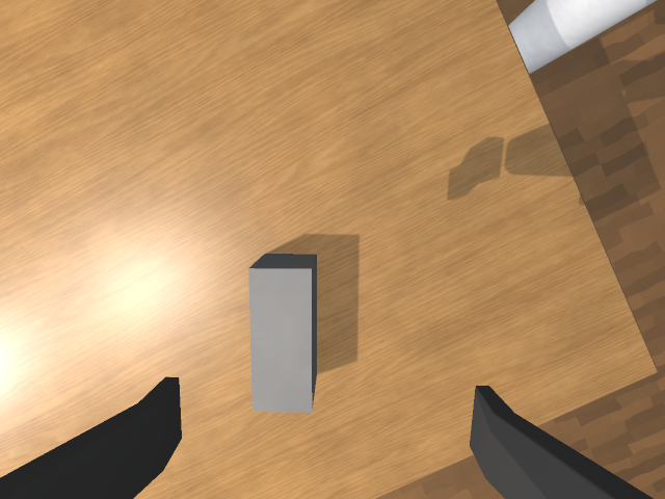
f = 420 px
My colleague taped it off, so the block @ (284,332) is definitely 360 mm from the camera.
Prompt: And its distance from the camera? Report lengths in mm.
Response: 360 mm

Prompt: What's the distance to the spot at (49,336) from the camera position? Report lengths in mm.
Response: ~444 mm

